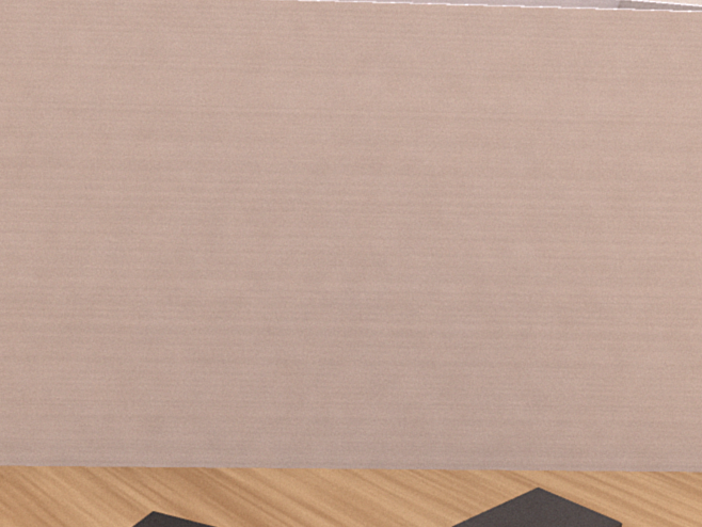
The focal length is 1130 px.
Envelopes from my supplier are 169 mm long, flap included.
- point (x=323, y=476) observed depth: 538 mm
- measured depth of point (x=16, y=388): 524 mm
